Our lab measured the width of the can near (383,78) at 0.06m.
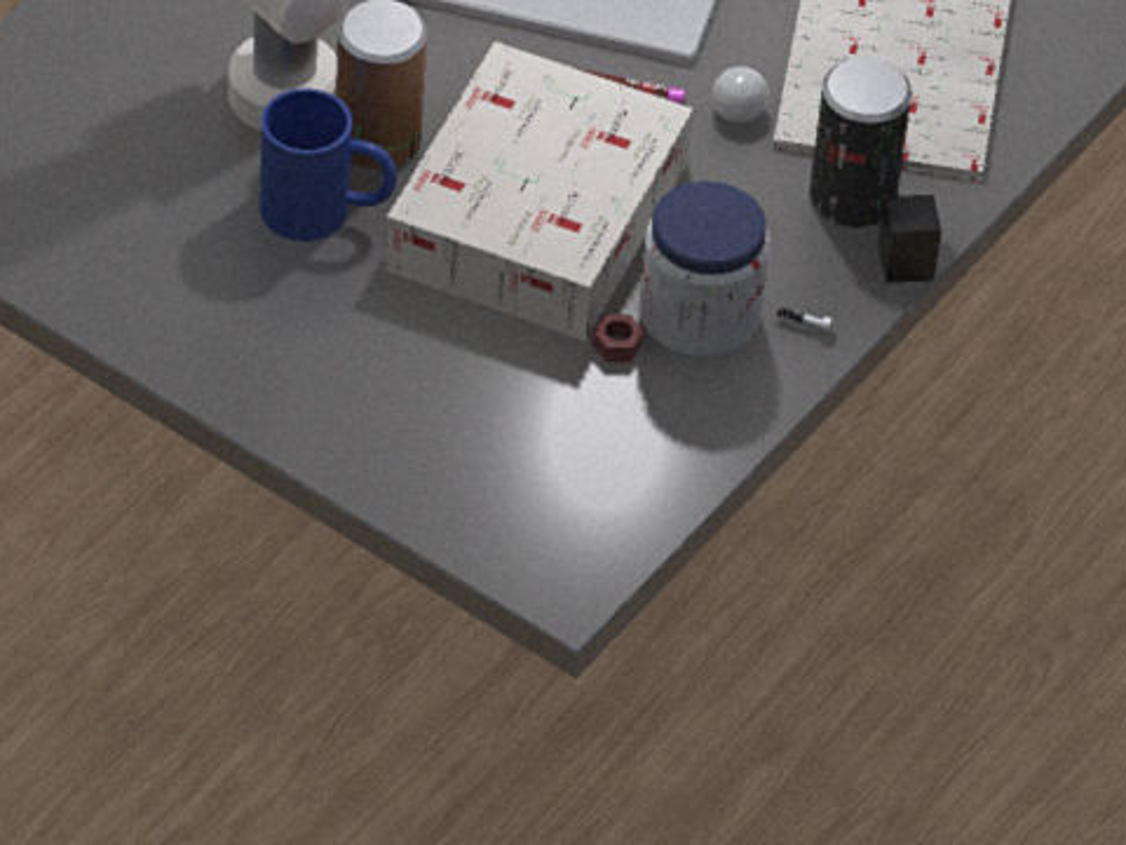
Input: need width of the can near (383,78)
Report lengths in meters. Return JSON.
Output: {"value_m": 0.06}
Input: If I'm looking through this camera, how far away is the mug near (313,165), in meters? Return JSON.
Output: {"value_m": 3.89}
